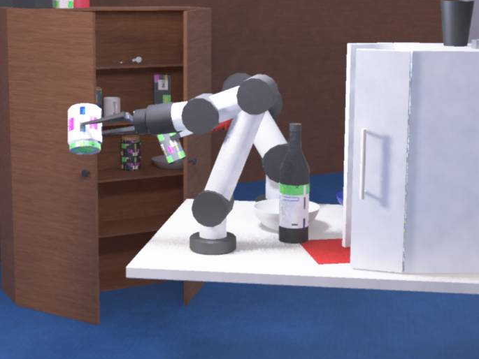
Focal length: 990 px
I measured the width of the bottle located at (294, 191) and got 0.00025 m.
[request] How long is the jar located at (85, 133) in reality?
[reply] 0.13 m
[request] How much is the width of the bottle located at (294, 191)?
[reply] About 0.07 m, going by the photo. Is 0.00025 m a typo?
